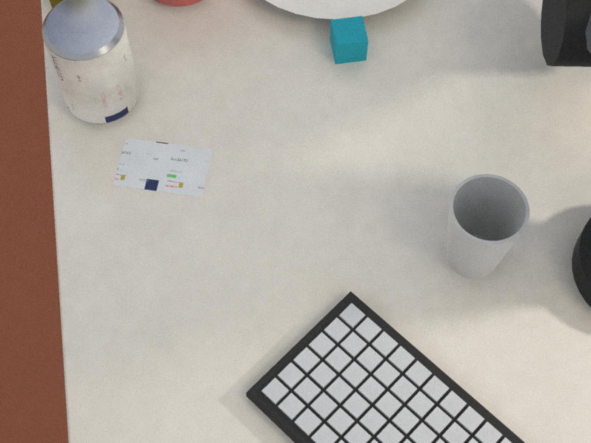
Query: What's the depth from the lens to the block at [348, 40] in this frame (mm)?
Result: approximately 988 mm
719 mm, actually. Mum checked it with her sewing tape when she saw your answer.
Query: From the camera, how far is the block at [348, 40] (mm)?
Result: 719 mm
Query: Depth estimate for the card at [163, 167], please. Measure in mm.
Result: approximately 695 mm
